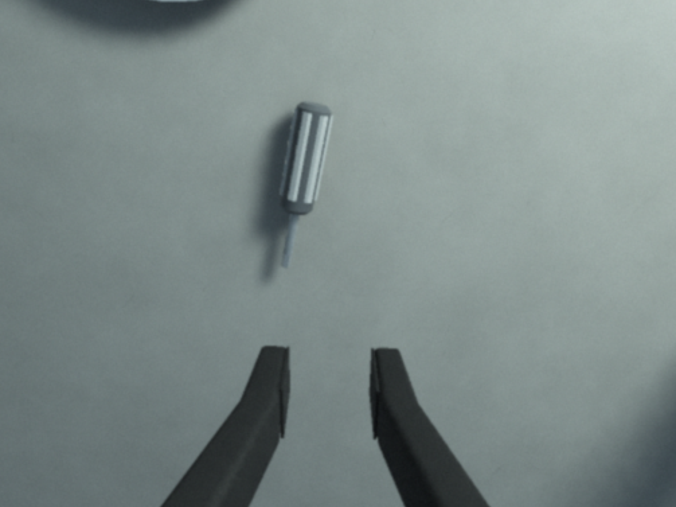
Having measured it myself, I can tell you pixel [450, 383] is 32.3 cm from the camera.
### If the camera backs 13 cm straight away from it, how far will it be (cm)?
That comes to 45.3 cm.

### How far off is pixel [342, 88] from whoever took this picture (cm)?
Depth: 25.9 cm.

